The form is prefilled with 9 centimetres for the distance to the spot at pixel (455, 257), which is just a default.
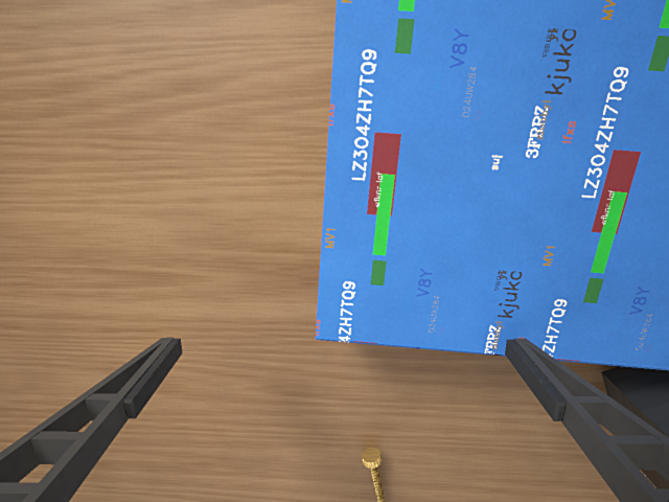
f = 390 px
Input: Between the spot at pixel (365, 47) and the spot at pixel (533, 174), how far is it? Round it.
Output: 5 centimetres
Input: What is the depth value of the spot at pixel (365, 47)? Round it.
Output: 8 centimetres
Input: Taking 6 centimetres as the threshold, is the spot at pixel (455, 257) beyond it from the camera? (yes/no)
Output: Yes
